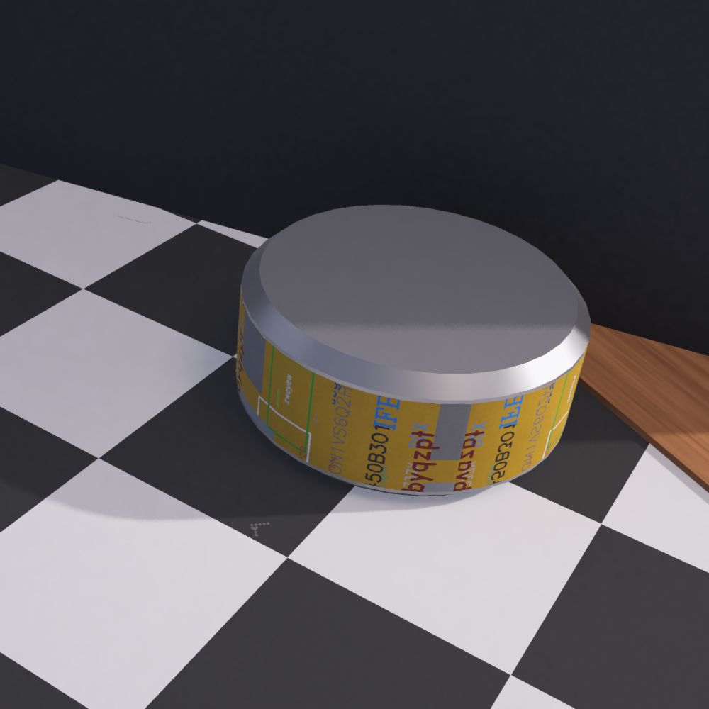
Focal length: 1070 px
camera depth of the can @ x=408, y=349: 23.3cm
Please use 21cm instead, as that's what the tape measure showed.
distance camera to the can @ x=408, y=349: 21cm
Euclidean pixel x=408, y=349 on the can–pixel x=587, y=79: 8.7cm
